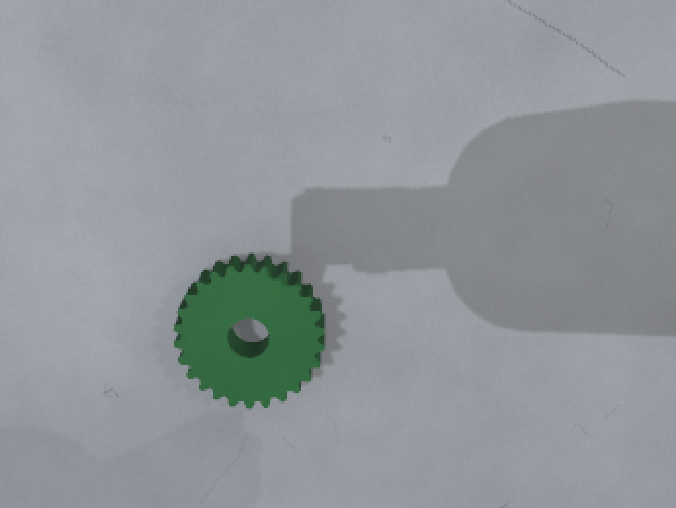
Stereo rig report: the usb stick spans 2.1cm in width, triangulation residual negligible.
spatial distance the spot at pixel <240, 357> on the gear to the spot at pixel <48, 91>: 8.4cm
